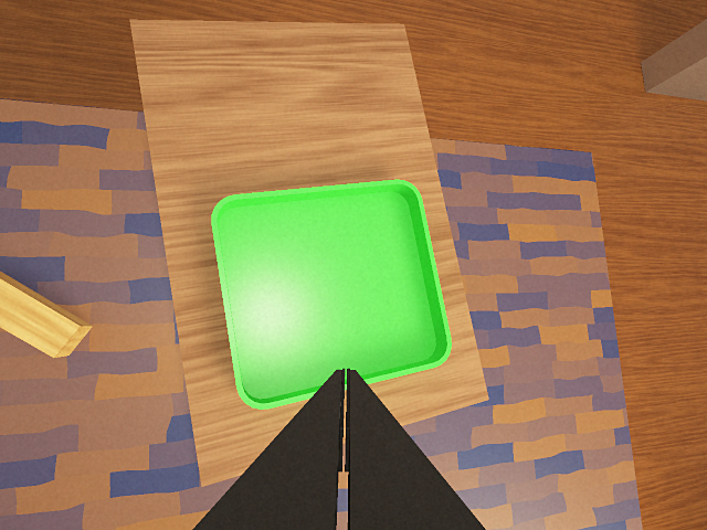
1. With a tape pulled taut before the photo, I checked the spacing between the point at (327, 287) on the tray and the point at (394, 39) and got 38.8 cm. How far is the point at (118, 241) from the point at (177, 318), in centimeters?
11.1 centimeters
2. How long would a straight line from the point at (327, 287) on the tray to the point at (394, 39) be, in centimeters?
38.8 centimeters
